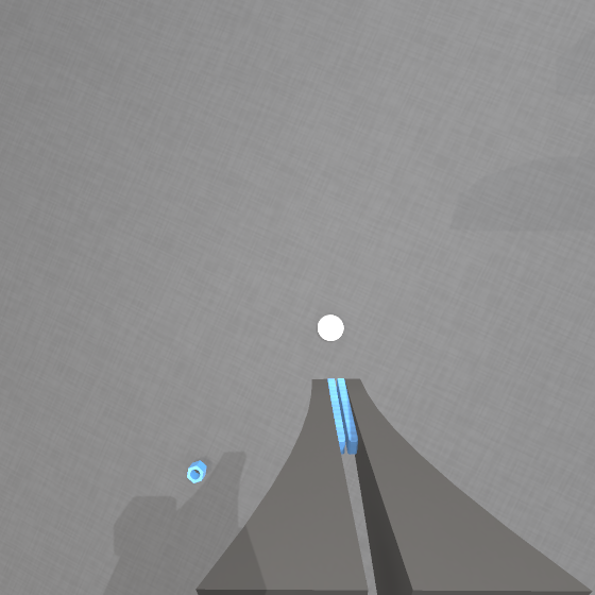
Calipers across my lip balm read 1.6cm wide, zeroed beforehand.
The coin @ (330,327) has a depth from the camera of 19.8cm.
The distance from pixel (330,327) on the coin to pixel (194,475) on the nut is 16.7cm.
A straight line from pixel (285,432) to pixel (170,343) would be 12.2cm long.
